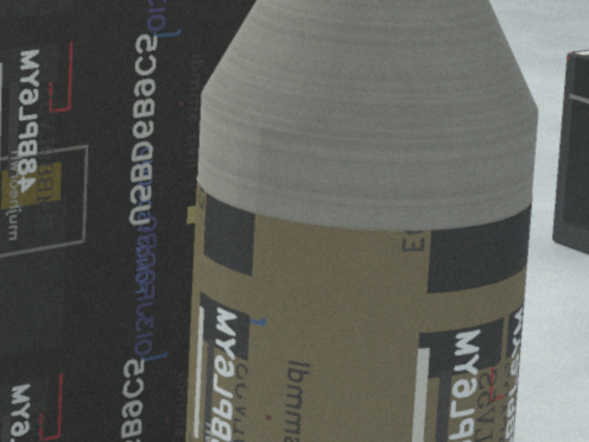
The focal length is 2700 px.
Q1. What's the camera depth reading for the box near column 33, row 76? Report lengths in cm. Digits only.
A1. 50.6

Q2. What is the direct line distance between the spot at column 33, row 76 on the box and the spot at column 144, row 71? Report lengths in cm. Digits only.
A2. 2.7

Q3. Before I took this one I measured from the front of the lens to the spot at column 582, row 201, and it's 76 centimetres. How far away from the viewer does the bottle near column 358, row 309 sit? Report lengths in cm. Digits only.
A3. 44

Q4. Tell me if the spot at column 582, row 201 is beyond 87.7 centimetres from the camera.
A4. Nope

